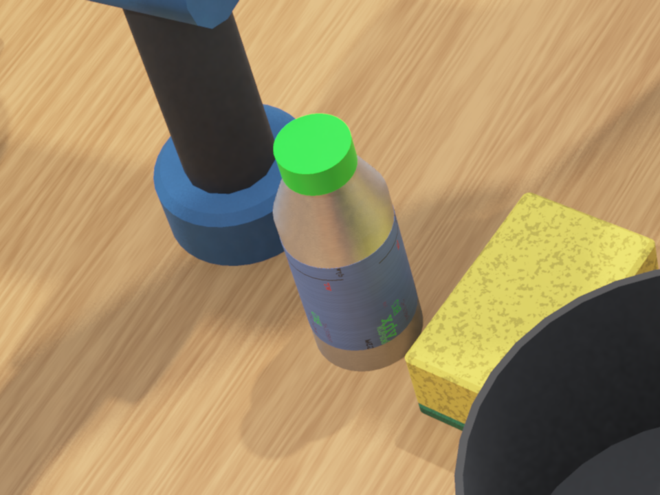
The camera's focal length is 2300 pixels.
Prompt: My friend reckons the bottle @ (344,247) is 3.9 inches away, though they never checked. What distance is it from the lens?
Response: 34.7 inches

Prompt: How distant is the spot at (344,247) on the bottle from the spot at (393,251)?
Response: 1.2 inches

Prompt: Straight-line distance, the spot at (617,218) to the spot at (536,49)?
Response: 4.2 inches

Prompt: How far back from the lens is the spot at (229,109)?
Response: 36.9 inches

